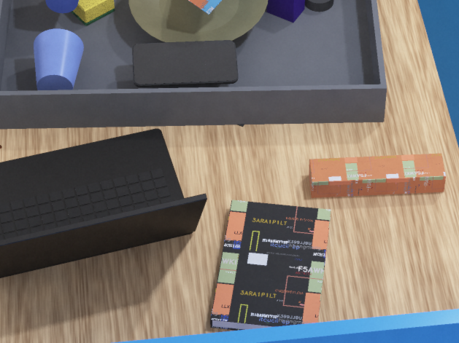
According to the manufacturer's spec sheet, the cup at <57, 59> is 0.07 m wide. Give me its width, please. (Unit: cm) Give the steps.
Actual span = 7.0 cm (as stated)
So the width is 7.0 cm.
